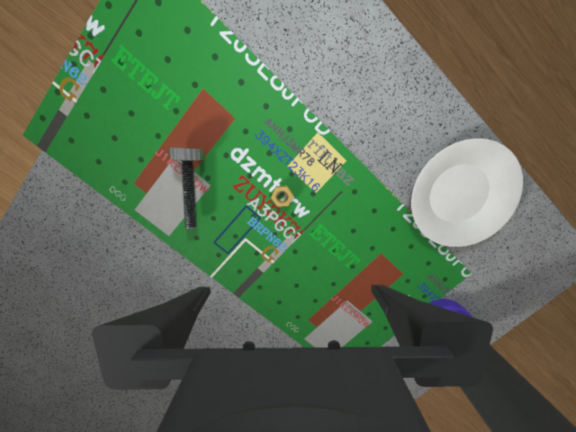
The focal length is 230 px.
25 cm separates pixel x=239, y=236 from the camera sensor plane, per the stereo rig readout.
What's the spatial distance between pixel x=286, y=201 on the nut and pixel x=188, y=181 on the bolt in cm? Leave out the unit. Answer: 9
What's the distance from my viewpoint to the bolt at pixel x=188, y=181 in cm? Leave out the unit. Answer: 22
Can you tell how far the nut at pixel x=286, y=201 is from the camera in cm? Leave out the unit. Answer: 23
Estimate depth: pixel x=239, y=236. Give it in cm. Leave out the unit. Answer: 25
